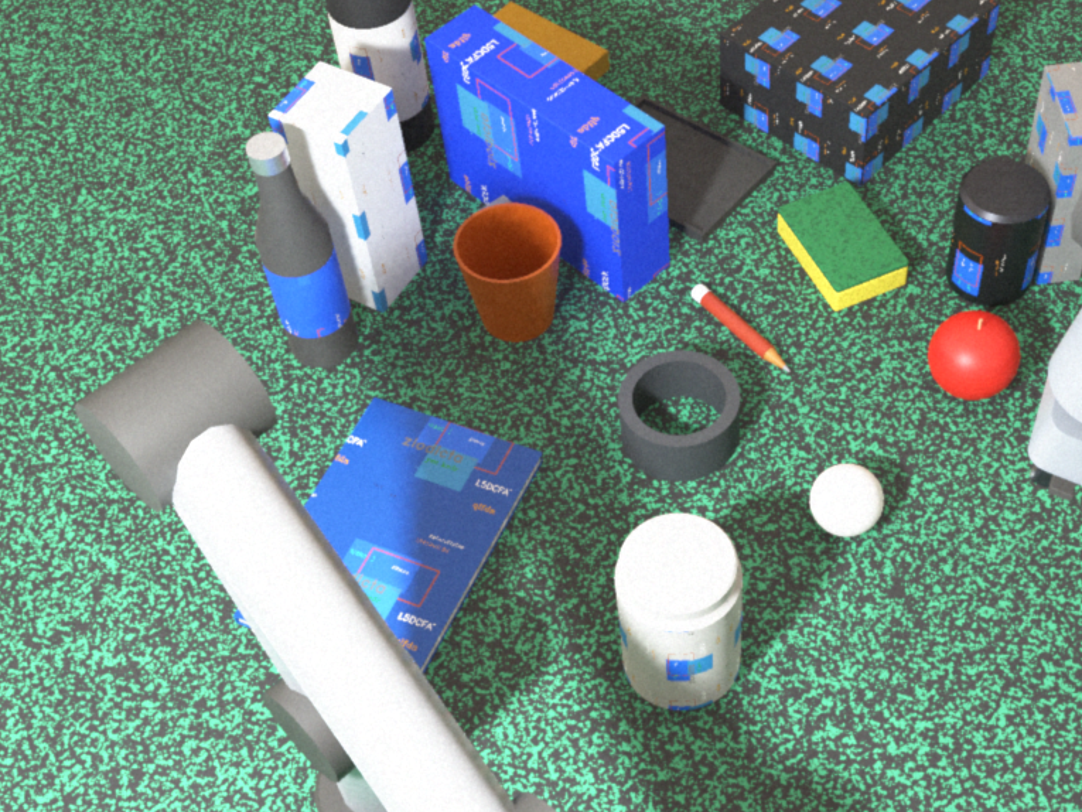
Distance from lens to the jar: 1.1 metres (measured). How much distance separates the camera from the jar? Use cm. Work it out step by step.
Distance from the camera ≈ 110.0 cm (your figure)
Answer: 110.0 cm
